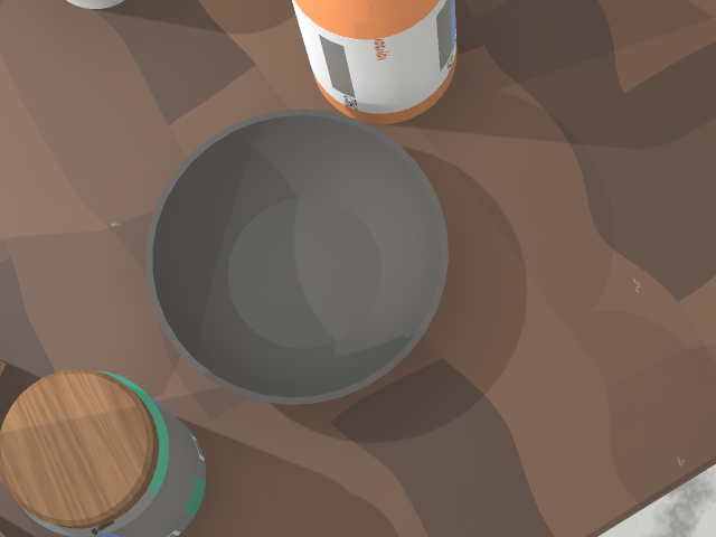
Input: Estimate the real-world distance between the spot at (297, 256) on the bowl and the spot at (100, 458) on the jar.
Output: 16.2 cm
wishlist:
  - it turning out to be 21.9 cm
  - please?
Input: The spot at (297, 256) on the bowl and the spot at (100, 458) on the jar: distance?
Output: 16.2 cm
